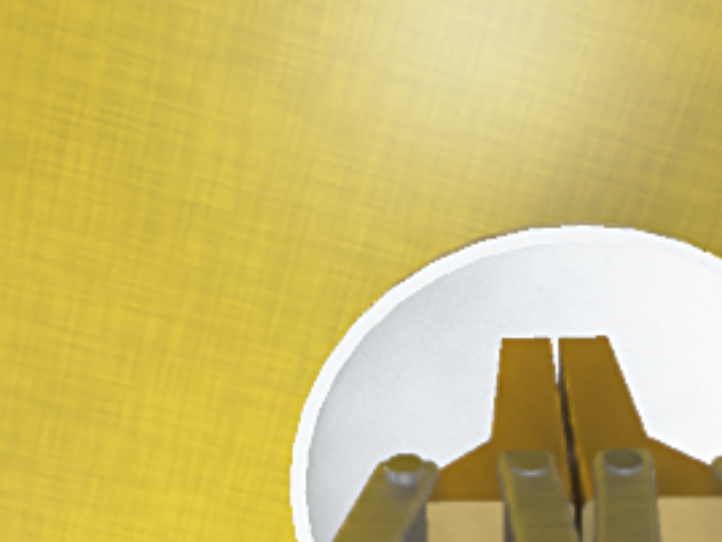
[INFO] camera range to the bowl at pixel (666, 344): 23.9 centimeters
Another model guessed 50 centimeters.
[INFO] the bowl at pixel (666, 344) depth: 23.9 centimeters
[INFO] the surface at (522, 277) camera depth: 23.2 centimeters
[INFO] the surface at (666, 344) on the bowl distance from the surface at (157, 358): 11.6 centimeters
